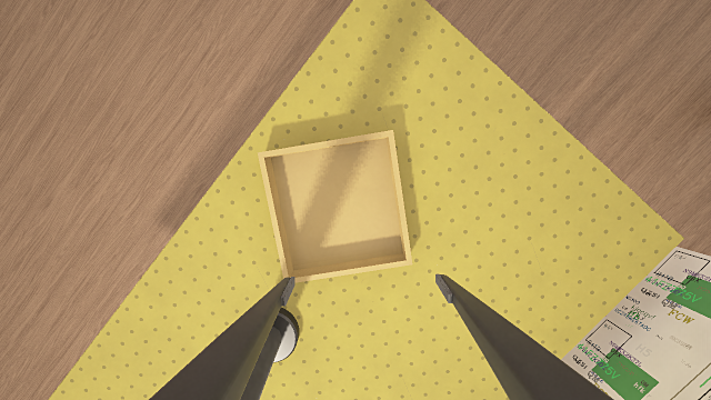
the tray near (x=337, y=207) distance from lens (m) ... 0.475
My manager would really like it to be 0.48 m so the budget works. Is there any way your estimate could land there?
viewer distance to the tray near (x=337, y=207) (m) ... 0.475
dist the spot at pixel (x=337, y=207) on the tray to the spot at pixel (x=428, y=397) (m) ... 0.359
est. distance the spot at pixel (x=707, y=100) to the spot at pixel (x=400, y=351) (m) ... 1.617
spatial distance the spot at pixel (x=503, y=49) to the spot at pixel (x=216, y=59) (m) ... 1.114
